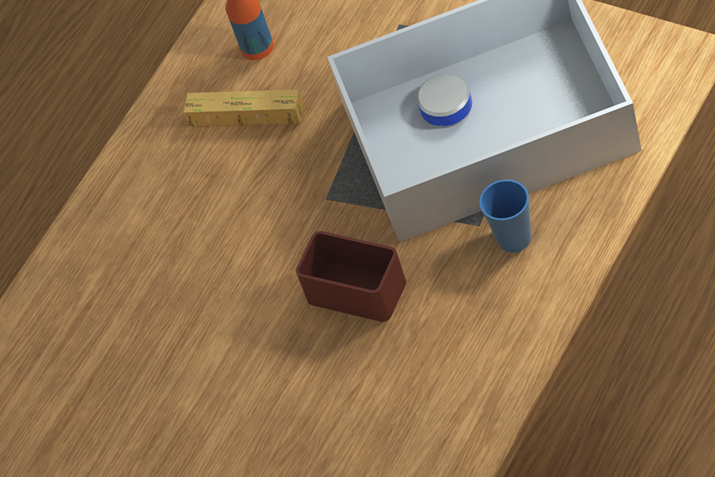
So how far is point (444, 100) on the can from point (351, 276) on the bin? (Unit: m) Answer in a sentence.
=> Taking depth into account, point (444, 100) on the can and point (351, 276) on the bin are 0.3 m apart.
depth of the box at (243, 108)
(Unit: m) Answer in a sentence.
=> Measured from the camera, the box at (243, 108) is 4.2 m away.
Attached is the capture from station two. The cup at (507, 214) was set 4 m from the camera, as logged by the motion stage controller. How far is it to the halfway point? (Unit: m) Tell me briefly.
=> That would be 2 m.
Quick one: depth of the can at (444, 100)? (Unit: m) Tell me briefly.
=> The can at (444, 100) is at a depth of 4.1 m.
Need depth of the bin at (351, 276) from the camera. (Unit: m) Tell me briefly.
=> The depth of the bin at (351, 276) is 4 m.
